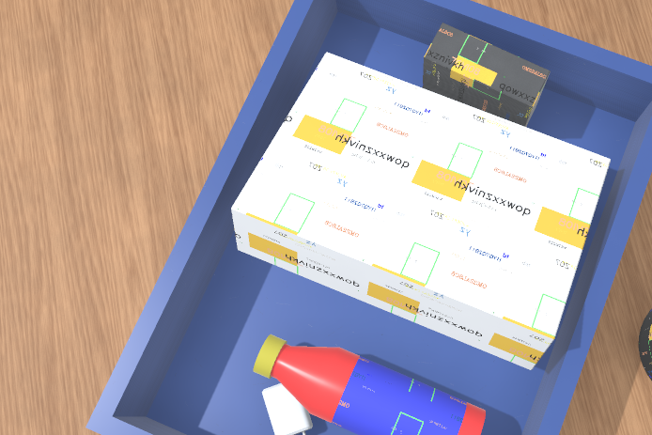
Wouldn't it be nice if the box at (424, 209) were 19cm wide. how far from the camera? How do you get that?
Physical size ≈ 23.4 cm
Opposite edges: (270, 144), (576, 266)
Apparent size = √((576 - 270)² + (266 - 144)²) = 329 px
Focal length ≈ 790 px
Depth = focal length · physical size / apparent size = 790 · 23.4 / 329 = 56.2 cm
